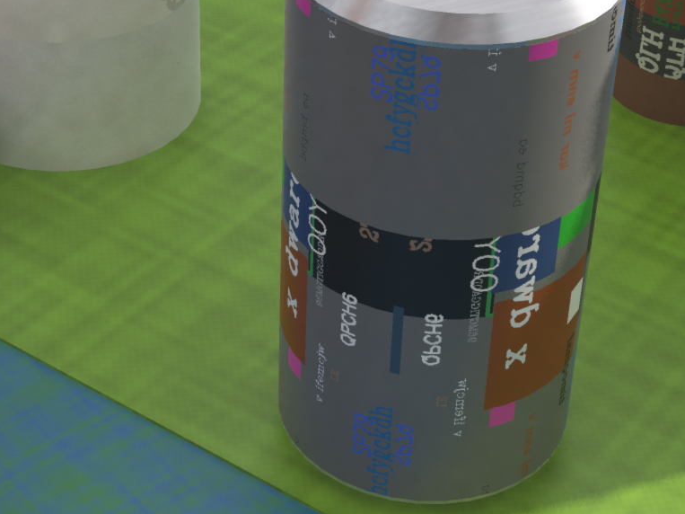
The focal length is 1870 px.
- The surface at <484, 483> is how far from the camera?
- 40.1cm
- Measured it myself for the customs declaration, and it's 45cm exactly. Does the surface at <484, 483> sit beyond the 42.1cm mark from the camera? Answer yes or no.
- Yes
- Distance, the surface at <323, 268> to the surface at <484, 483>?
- 7.1cm
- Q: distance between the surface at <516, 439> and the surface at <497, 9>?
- 11.7cm
